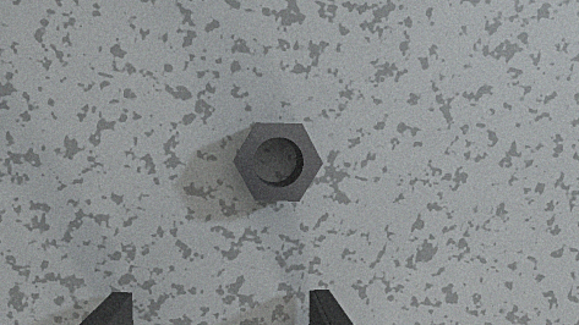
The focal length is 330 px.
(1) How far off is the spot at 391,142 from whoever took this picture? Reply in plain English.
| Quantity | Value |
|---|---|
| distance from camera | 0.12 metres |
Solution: The depth is 0.12 metres.
